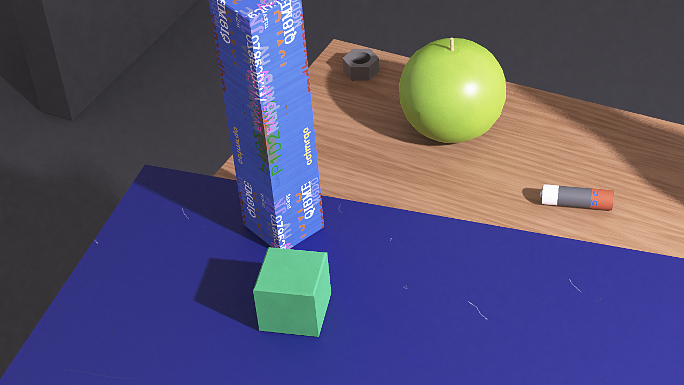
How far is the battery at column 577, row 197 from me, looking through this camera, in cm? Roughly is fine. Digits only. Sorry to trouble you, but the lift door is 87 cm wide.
92
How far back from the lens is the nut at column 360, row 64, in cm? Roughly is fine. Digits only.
105
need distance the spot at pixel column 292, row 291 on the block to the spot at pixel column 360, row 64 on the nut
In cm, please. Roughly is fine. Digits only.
29
